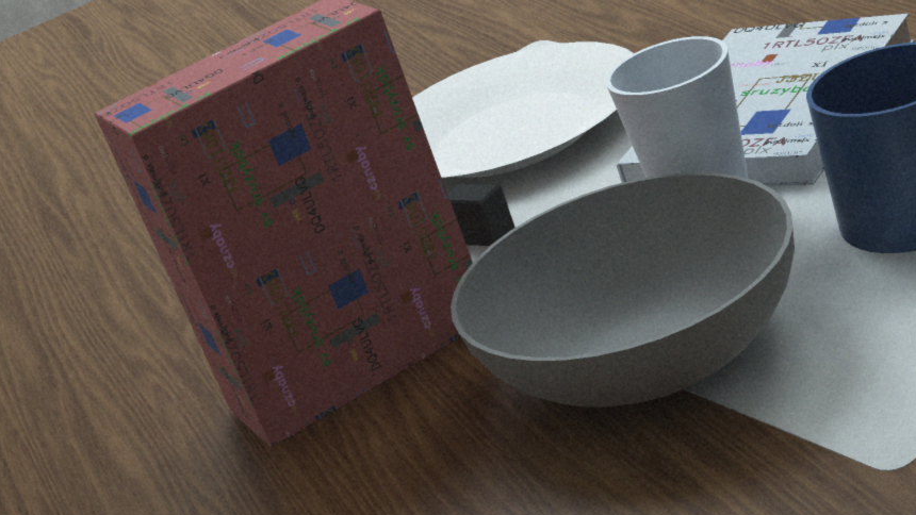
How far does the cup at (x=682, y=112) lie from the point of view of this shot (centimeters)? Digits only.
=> 104.9
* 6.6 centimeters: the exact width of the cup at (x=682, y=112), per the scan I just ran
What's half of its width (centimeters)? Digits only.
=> 3.3
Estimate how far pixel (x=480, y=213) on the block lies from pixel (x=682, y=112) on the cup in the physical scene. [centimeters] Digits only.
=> 18.1
